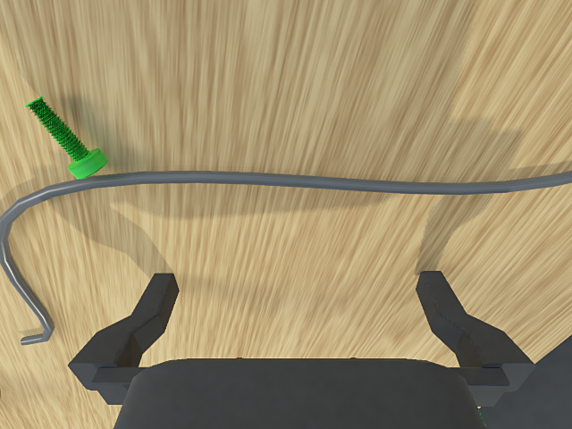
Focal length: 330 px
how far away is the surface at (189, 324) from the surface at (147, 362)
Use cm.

4.7 cm

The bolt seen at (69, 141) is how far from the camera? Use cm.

10.3 cm

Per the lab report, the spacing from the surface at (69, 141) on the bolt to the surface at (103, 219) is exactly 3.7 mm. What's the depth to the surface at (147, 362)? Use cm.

19.4 cm

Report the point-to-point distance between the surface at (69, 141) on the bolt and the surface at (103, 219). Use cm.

That 3.7 mm doesn't fit this picture. I'd estimate 3.7 cm.

